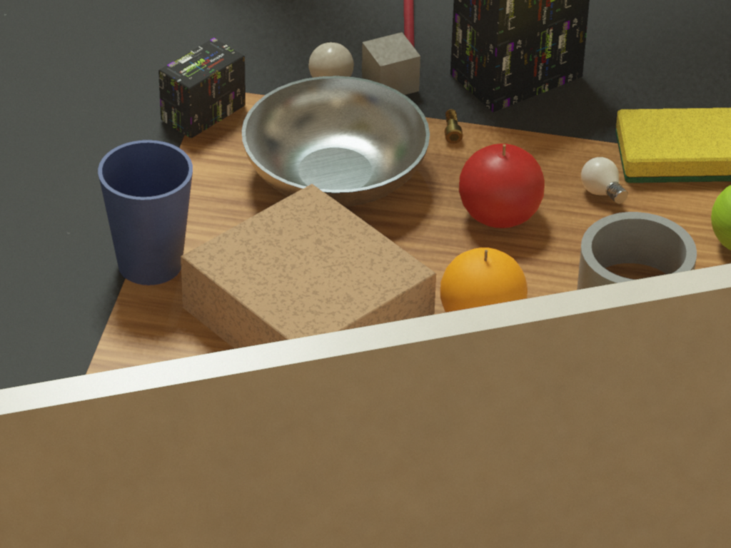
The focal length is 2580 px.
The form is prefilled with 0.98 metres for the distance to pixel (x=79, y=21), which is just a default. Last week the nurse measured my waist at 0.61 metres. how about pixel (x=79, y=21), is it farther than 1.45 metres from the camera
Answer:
Yep.
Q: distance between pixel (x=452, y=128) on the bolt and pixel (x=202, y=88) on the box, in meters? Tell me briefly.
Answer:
0.22 metres
